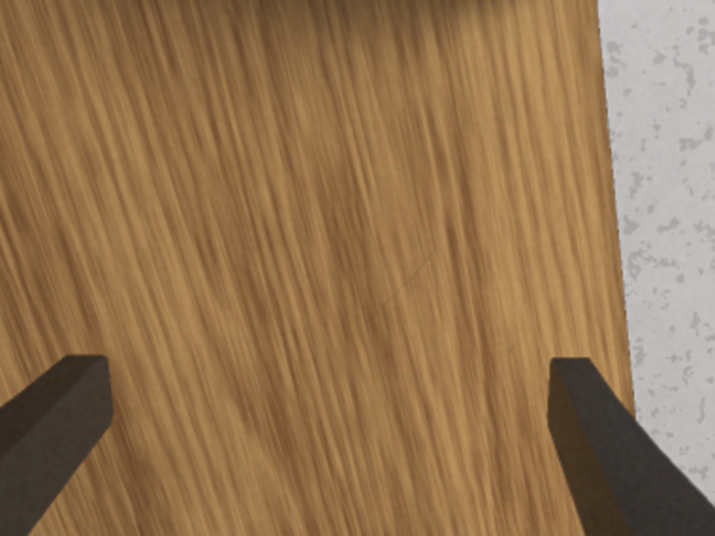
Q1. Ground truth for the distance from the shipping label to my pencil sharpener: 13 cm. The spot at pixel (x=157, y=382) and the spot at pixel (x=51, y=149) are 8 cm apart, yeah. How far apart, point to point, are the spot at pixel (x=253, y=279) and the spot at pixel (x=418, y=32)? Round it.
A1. 9 cm

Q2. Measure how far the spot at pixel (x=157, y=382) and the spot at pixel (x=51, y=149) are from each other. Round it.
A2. 8 cm

